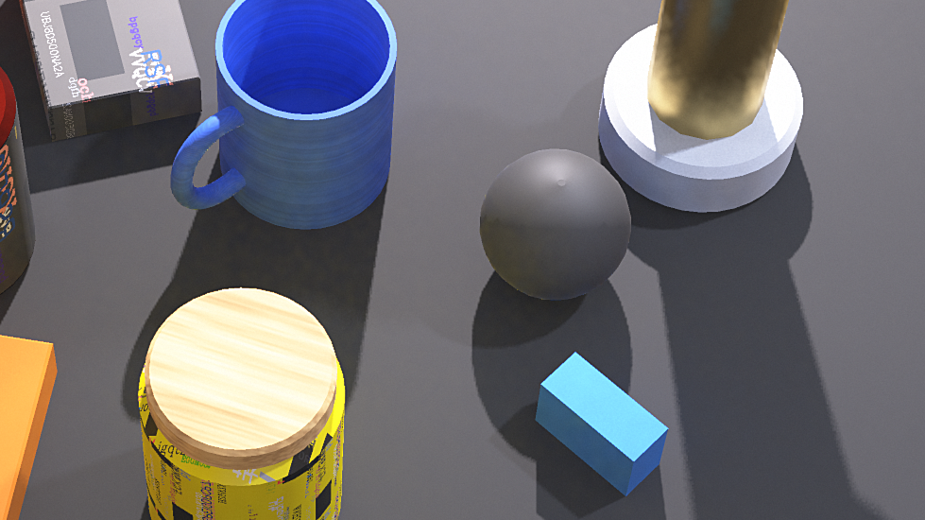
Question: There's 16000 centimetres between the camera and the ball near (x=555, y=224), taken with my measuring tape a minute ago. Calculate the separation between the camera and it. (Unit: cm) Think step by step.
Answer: 16000 centimetres can't be right, so I'll go by the picture.
Actual size ≈ 6.5 cm
Opposite edges: (502, 171), (608, 277)
Apparent size = √((608 − 502)² + (277 − 171)²) = 150 px
Focal length ≈ 2640 px
Distance = focal length × actual size / apparent size = 2640 × 6.5 / 150 = 114.4 cm
